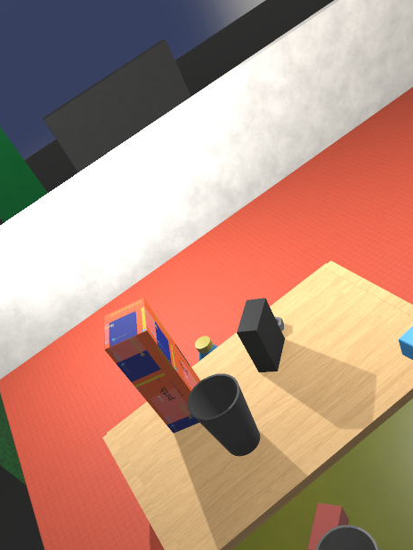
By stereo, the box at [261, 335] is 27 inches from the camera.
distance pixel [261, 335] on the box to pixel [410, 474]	10 inches
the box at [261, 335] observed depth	27 inches
